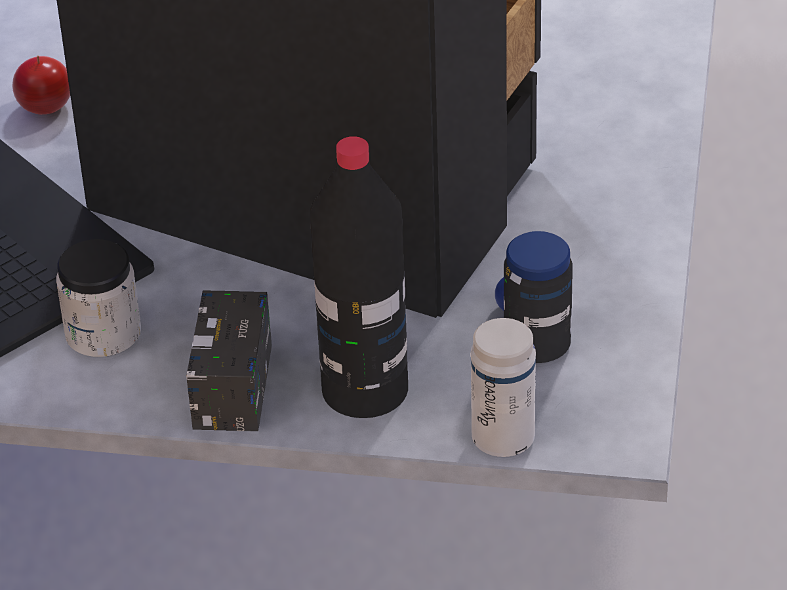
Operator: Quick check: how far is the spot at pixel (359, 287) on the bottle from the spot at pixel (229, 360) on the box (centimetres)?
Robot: Approximately 17 cm.
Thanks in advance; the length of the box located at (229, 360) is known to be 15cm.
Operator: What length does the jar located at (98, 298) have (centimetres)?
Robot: It's 12 cm long.
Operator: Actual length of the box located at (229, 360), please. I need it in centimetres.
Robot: Using the given value, 15 cm.
